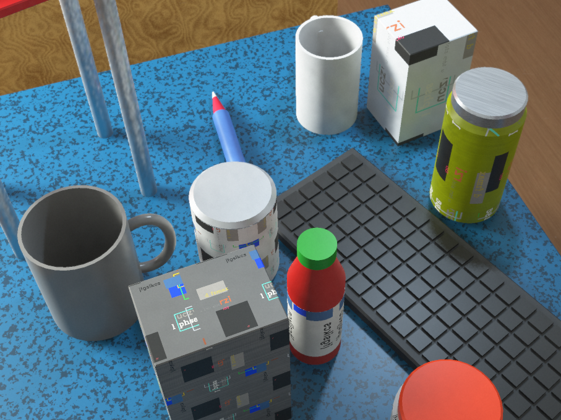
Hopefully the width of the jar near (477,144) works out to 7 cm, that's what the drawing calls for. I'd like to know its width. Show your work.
Depth ≈ 73.9 cm
Endpoints: (440, 133), (514, 156)
Size in the image = √((514 − 440)² + (156 − 133)²) = 77 px
Focal length ≈ 820 px
Physical size = depth × size in the image ÷ focal length = 73.9 × 77 ÷ 820 = 6.9 cm
